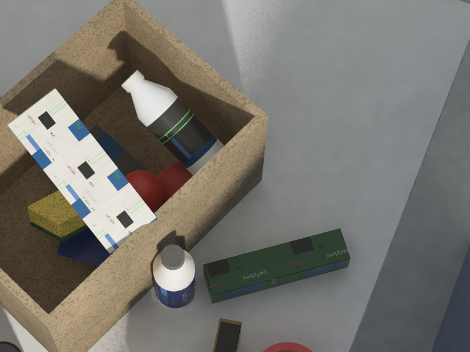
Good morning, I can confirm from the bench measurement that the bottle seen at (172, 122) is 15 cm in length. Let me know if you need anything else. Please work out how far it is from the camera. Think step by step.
Actual size = 15.0 cm (your figure)
Edge pixels: (128, 77), (208, 160)
Size in the image = sqrt((208 - 128)^2 + (160 - 77)^2) = 115 px
Focal length ≈ 1260 px
Distance = focal length * actual size / size in the image = 1260 * 15.0 / 115 = 164.3 cm
